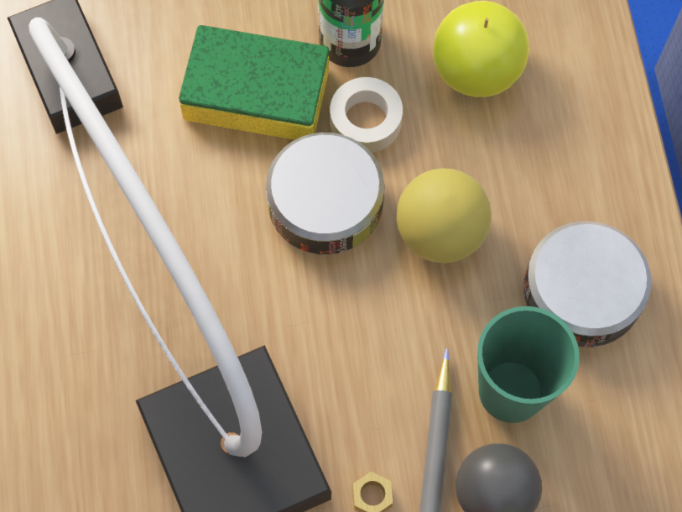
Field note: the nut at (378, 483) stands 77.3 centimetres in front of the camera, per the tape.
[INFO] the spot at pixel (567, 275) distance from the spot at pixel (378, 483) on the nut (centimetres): 16.2
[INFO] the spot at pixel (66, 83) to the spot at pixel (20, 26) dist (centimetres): 13.1
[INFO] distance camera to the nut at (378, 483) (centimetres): 77.3
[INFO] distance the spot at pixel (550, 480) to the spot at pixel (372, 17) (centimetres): 29.4
